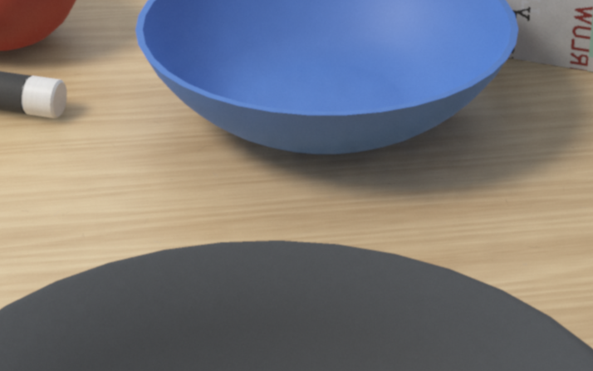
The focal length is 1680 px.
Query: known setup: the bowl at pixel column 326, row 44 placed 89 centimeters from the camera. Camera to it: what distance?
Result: That's 89 centimeters.
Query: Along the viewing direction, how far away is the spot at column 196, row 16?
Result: 86.9 centimeters from the camera.
